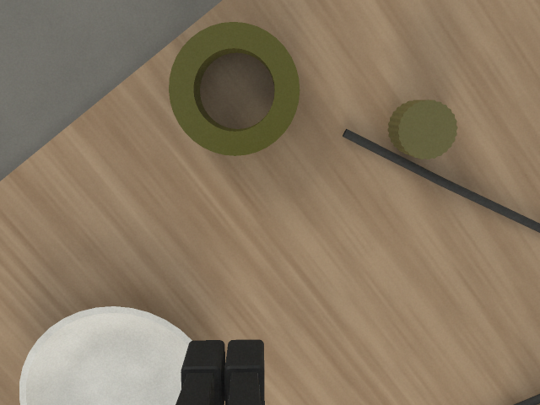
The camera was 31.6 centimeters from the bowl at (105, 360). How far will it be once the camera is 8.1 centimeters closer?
23.5 centimeters
